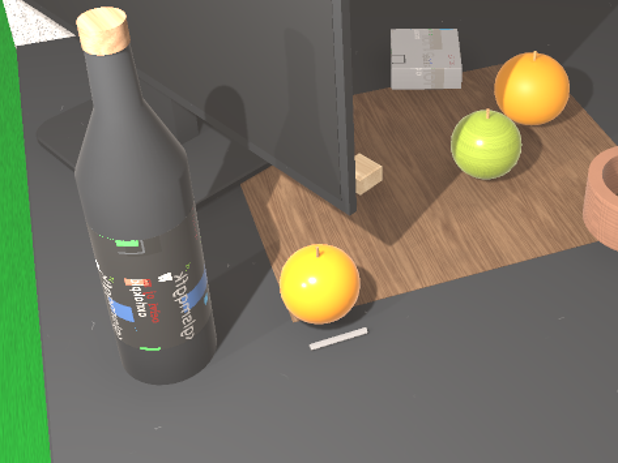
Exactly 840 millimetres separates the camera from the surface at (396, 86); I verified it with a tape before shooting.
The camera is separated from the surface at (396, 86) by 840 millimetres.
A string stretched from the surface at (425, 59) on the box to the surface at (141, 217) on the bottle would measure 381 millimetres.
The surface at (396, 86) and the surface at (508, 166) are 155 millimetres apart.
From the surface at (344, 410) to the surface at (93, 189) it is 196 millimetres.
